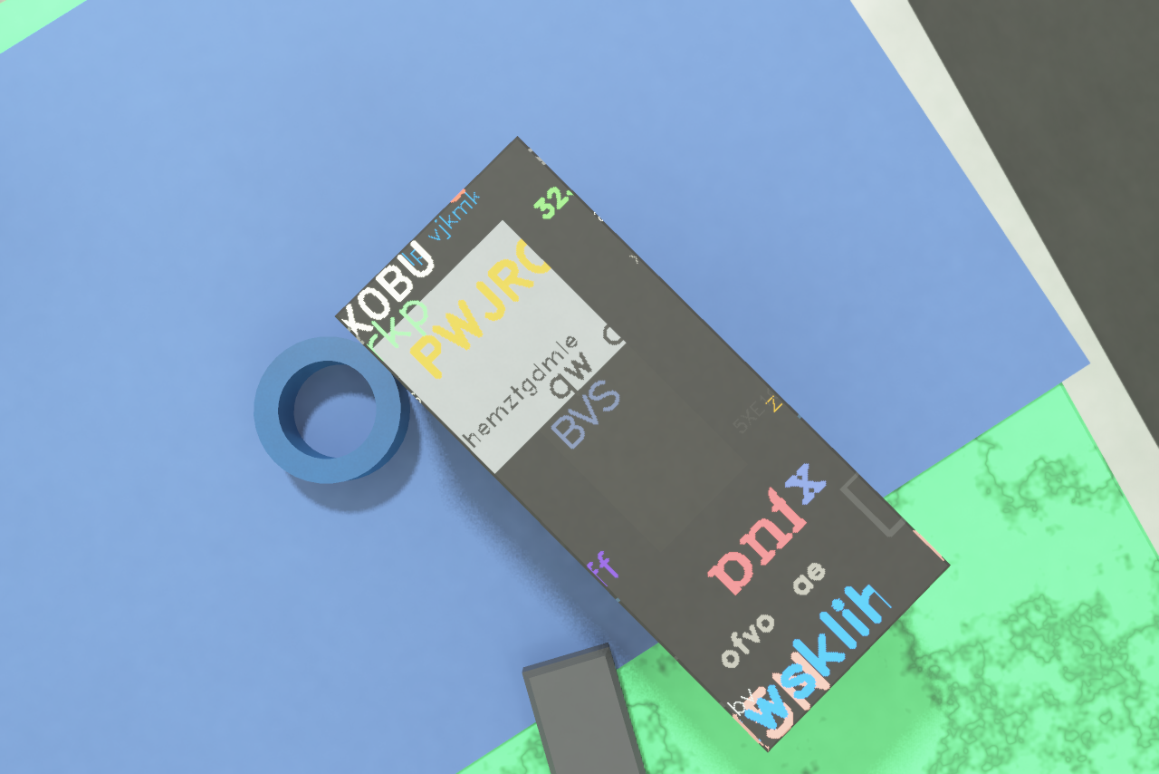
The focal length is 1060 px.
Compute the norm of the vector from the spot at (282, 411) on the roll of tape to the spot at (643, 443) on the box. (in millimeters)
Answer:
It's about 139 mm.
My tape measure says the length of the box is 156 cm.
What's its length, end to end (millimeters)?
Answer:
156 cm can't be right. It looks like about 156 mm.
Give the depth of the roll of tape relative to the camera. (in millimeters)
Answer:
I'd estimate 349 mm.
